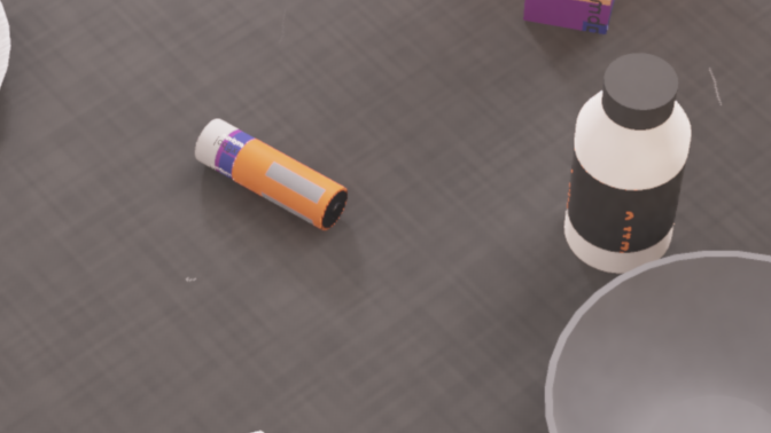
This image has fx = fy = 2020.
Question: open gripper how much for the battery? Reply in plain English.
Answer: It's about 2 centimeters across.

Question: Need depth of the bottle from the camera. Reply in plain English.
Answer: Close to 82.7 centimeters.

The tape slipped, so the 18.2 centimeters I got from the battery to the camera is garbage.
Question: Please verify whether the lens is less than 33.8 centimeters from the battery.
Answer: No.

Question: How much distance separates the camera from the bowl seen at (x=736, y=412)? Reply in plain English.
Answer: Estimated at 84.5 centimeters.

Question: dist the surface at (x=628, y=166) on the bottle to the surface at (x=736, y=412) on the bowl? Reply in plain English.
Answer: roughly 11.3 centimeters

